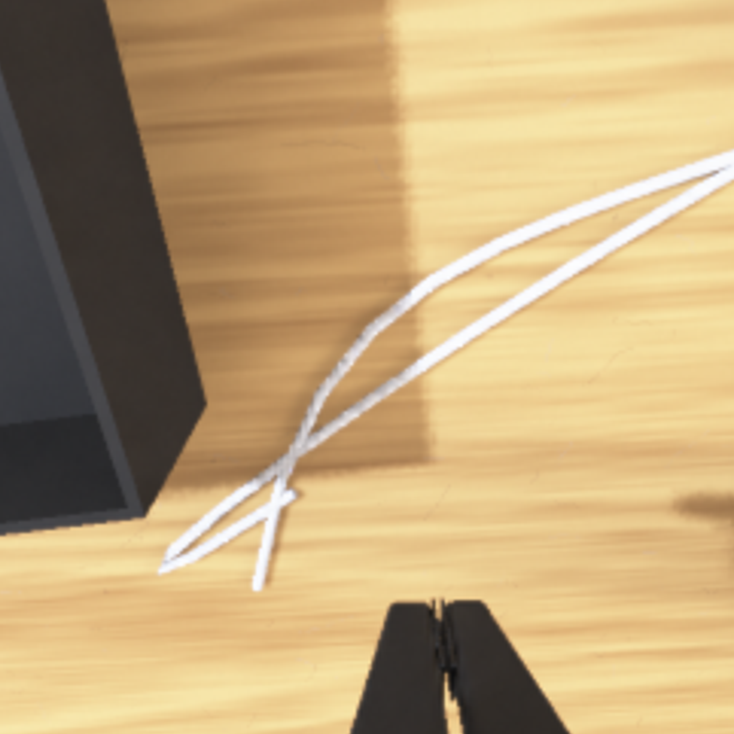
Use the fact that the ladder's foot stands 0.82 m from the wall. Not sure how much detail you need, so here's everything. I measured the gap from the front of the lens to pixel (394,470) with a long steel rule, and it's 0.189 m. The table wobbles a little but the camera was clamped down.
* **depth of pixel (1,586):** 0.198 m
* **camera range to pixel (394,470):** 0.189 m
